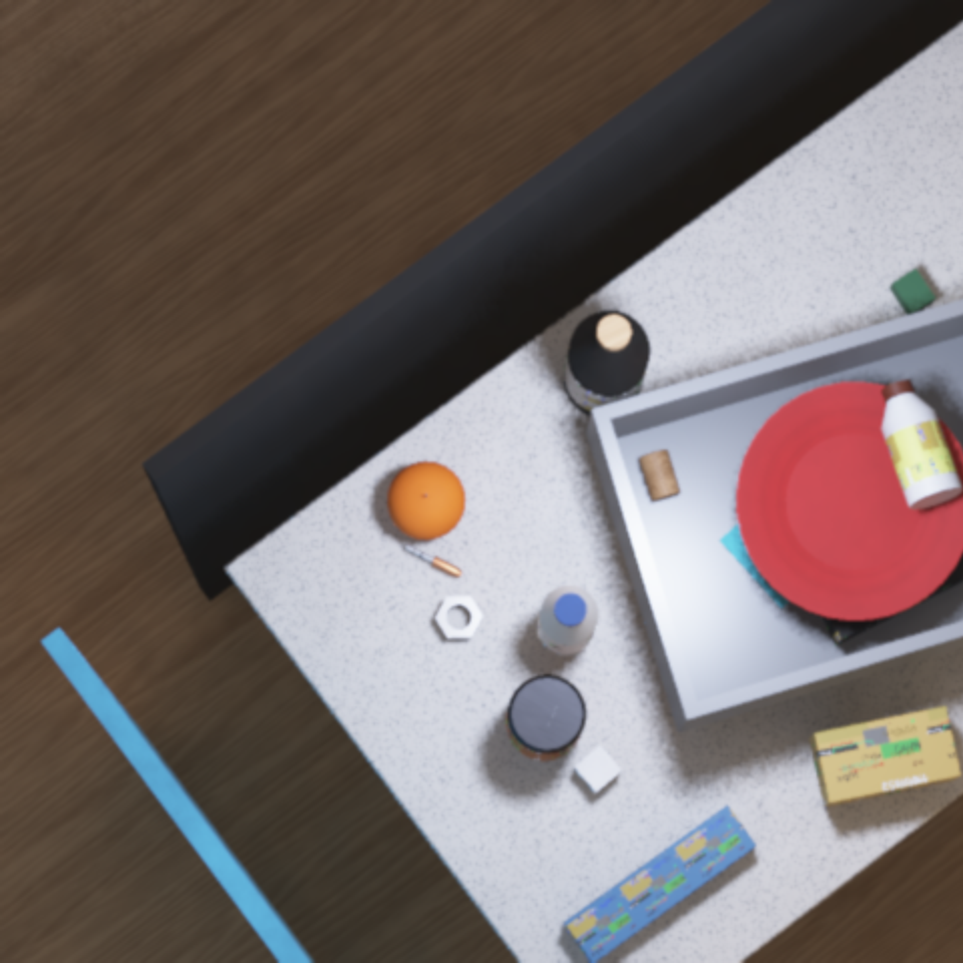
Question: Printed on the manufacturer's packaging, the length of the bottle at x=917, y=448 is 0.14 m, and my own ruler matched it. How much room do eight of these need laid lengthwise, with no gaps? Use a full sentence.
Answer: That comes to 1.12 m.

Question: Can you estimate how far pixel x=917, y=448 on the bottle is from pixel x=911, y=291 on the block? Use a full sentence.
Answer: Pixel x=911, y=291 on the block and pixel x=917, y=448 on the bottle are 0.25 m apart.

